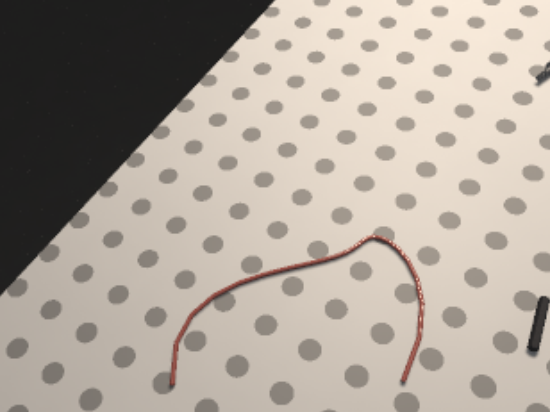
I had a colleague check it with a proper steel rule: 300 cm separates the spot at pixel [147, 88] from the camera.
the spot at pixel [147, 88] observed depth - 300 cm.
